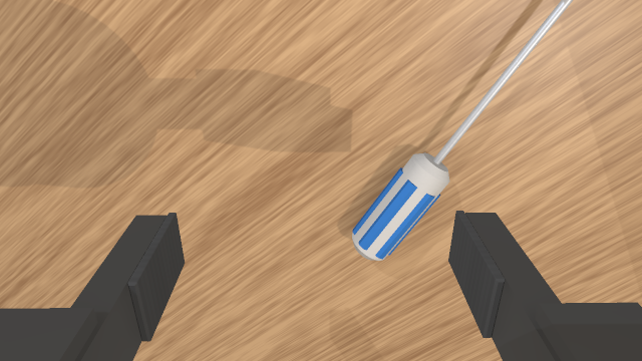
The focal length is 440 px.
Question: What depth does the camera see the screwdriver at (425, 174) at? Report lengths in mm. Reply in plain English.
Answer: Its depth is about 165 mm.

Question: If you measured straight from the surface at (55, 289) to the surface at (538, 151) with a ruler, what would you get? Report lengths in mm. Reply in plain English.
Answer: Around 234 mm, point to point.

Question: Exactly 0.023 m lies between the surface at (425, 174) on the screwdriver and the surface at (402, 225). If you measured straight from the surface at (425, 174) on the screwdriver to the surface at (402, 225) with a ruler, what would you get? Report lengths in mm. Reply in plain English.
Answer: Based on your figure, 23 mm.

